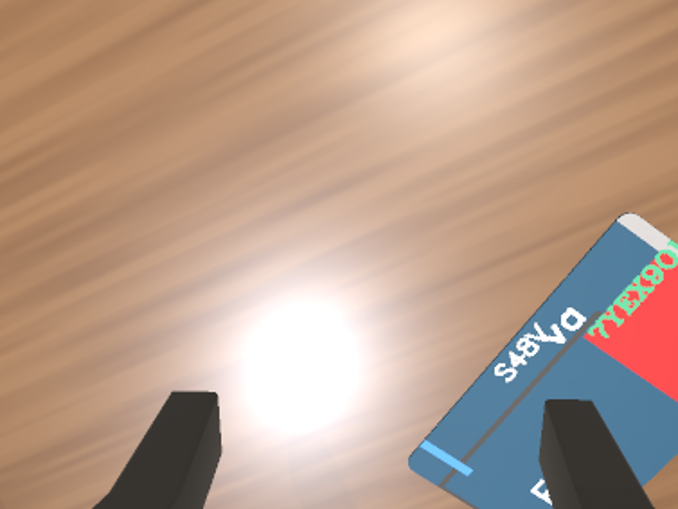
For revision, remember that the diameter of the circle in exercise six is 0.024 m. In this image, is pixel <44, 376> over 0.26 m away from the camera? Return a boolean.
false
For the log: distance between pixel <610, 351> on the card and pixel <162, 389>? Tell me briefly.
0.11 m or so.
